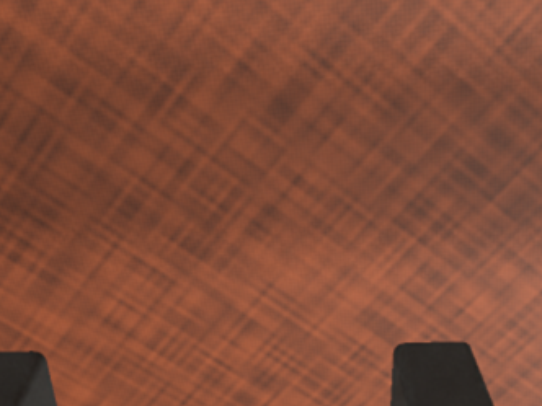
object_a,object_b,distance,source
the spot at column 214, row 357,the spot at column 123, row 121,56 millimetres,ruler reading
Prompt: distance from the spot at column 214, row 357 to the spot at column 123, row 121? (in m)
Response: No need to estimate: it's 0.056m.

